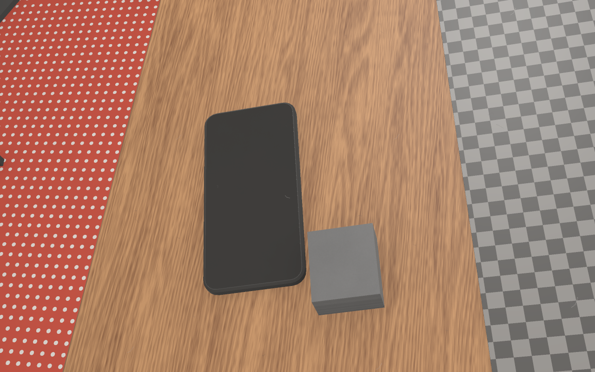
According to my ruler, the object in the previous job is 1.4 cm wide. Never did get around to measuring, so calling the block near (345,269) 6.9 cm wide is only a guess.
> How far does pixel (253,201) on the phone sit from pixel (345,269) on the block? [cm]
9.5 cm.
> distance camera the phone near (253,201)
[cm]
56.1 cm.
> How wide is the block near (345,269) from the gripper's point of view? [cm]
4.5 cm.
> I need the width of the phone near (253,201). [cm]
7.1 cm.
